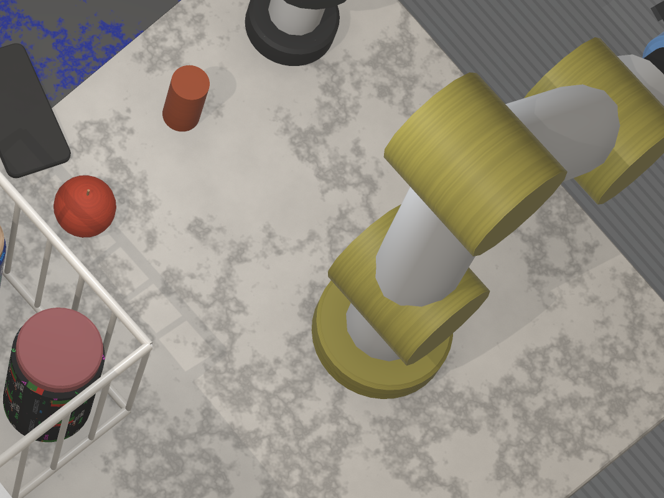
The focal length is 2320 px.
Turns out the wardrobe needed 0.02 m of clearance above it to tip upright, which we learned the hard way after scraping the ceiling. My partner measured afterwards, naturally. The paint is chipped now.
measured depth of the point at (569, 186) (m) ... 3.44
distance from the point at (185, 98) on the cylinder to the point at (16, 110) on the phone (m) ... 0.18
